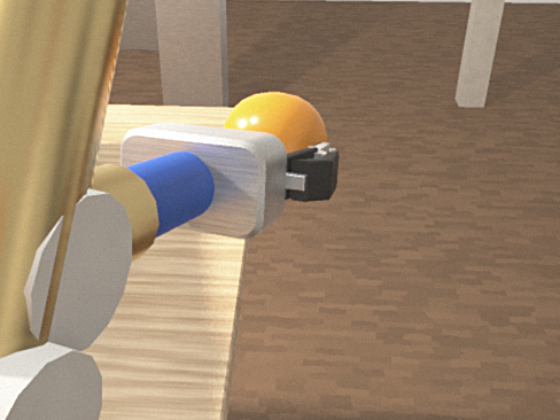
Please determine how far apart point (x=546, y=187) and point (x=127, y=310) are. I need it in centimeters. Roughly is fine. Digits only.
230

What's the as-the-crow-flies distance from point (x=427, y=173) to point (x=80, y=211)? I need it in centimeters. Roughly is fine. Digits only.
249

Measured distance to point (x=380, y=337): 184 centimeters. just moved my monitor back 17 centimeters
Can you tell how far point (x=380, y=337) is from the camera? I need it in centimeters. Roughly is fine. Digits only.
184

